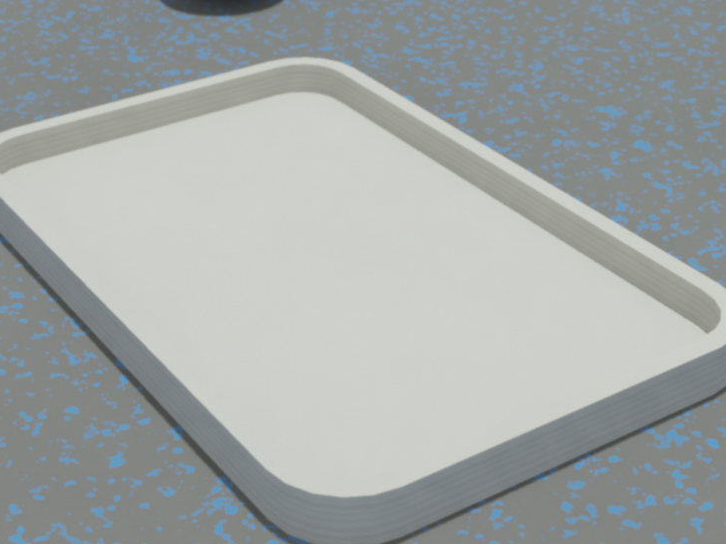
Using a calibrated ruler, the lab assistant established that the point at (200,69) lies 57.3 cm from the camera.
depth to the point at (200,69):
57.3 cm.
